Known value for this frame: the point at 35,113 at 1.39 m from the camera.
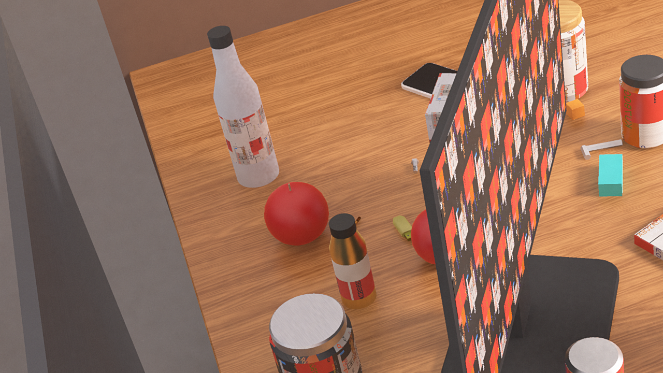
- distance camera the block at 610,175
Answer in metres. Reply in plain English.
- 1.09 m.
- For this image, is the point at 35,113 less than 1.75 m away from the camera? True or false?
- true
